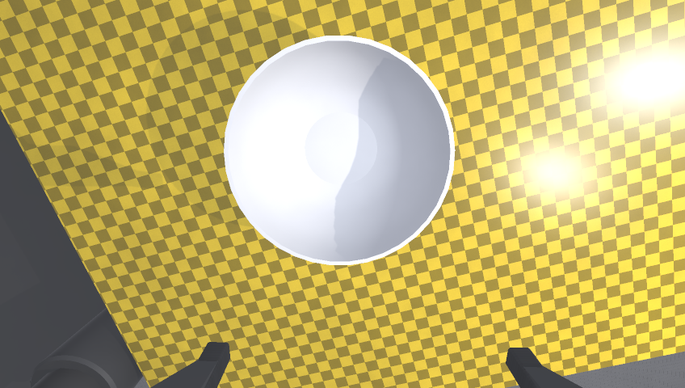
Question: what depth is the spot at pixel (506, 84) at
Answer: About 26.2cm from the camera.

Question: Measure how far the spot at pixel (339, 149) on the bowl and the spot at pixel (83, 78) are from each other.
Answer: Around 21.8cm.

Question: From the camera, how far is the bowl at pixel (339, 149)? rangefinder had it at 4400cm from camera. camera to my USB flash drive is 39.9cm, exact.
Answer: 4400cm can't be right. It looks like about 27.5cm.

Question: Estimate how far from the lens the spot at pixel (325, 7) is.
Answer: It's roughly 25cm from the lens.

